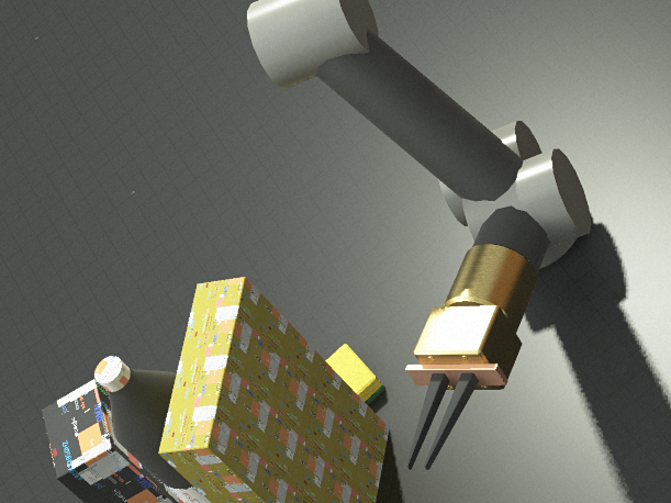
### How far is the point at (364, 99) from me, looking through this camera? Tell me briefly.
Looks like 8.2 feet.

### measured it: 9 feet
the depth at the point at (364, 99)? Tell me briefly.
9 feet.

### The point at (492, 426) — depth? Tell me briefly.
The depth is 10.1 feet.

